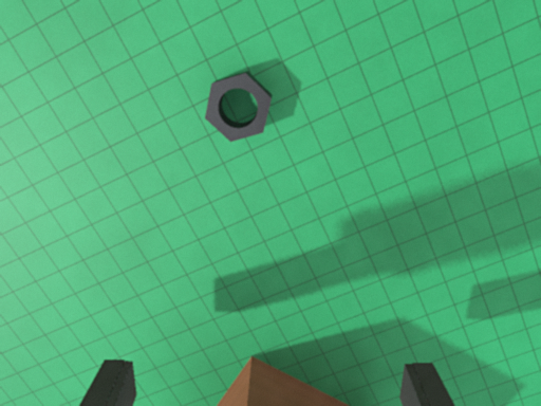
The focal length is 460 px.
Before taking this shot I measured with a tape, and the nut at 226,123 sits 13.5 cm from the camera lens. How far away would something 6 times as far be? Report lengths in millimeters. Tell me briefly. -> It works out to 810 mm.
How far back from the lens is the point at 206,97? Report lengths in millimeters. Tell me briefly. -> The camera is 141 mm from the point at 206,97.
